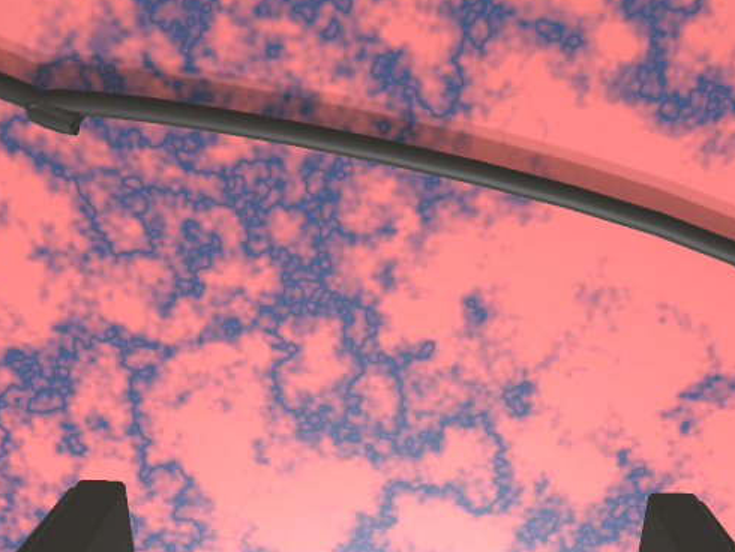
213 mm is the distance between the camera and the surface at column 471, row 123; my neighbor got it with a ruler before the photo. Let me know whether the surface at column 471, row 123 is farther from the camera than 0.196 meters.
yes
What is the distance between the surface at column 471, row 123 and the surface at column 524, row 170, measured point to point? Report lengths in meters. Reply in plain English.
Straight line: 0.022 meters.
